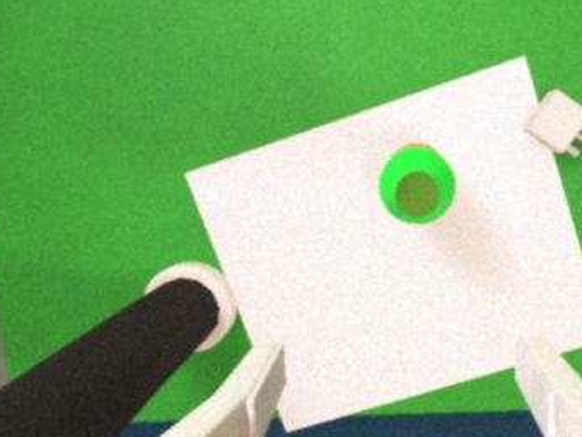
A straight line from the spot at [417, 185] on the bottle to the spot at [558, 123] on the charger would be 19 centimeters long.
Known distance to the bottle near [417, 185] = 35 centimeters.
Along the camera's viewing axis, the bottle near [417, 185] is 35 centimeters out.
